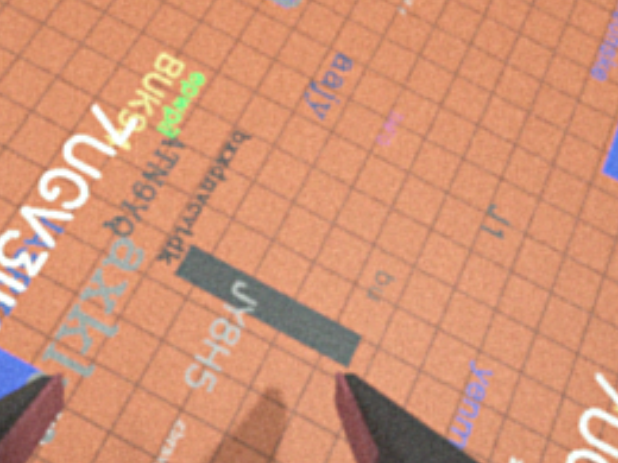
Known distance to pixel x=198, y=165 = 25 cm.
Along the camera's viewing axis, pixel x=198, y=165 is 25 cm out.
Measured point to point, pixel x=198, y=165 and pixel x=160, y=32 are 7 cm apart.
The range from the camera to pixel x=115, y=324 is 22 cm.
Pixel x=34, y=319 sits 22 cm from the camera.
